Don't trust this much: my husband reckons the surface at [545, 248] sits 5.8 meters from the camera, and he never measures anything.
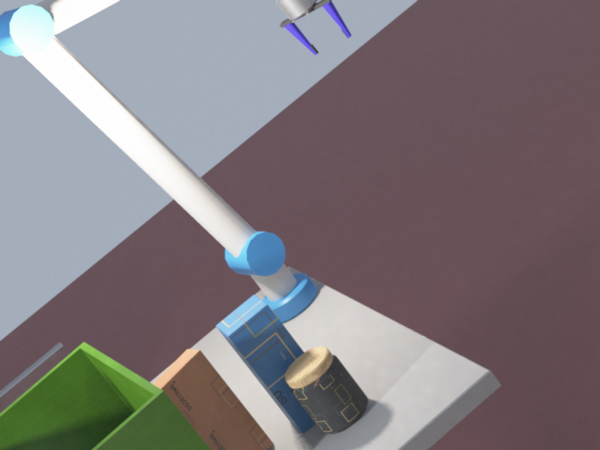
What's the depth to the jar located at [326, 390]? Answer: The jar located at [326, 390] sits about 2.52 meters away.
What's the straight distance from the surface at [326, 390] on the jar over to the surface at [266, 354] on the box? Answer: About 0.11 meters.
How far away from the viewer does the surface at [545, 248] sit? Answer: The surface at [545, 248] sits about 4.82 meters away.
